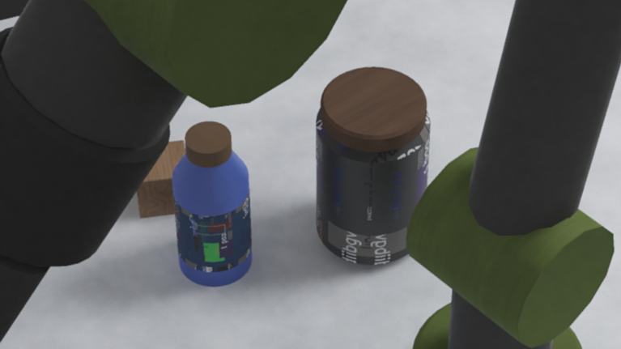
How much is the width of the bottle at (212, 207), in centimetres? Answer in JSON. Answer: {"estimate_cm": 4.9}
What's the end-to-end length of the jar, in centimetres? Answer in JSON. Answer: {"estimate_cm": 13.7}
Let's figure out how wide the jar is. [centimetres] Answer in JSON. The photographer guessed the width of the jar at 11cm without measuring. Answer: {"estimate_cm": 7.4}
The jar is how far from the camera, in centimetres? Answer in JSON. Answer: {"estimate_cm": 117.3}
